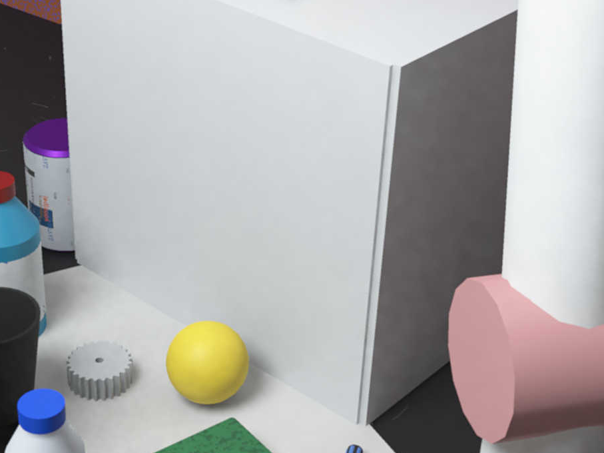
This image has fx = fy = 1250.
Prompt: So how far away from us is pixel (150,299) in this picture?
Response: 112.4 cm

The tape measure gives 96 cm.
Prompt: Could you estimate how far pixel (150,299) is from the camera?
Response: 96 cm

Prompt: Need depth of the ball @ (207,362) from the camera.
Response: 83.3 cm

